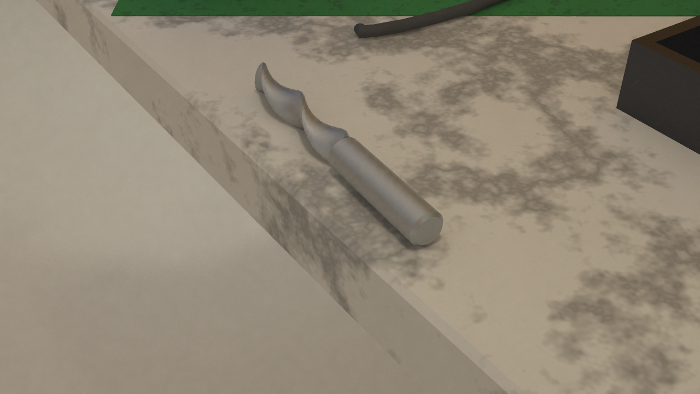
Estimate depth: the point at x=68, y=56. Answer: approximately 1.775 meters
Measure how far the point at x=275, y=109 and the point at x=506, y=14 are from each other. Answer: approximately 0.124 meters
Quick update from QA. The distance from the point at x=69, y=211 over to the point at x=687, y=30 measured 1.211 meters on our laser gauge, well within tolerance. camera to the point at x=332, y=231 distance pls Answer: approximately 0.237 meters
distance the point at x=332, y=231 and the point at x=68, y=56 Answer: approximately 1.679 meters
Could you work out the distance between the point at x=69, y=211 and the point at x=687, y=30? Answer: 1.211 meters
